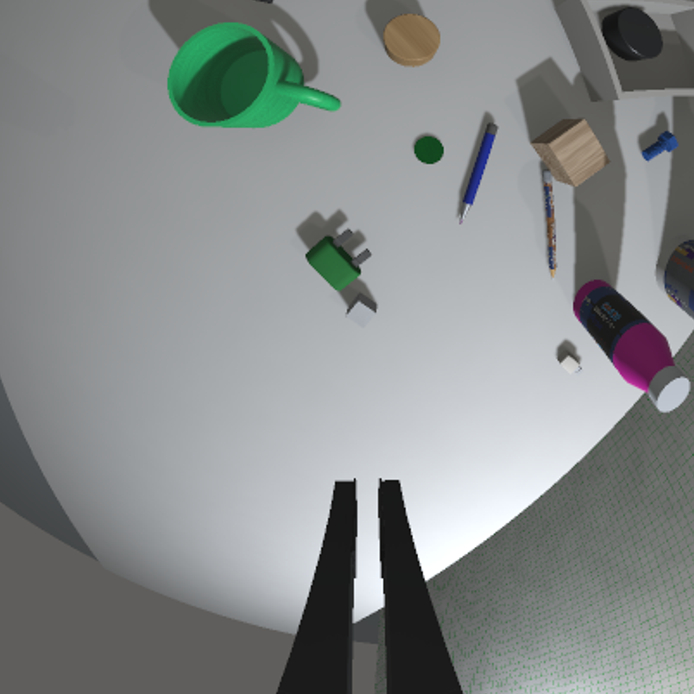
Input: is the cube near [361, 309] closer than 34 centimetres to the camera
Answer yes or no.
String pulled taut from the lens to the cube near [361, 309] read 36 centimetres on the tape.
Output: no
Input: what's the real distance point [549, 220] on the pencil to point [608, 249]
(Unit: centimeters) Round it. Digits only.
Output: 9
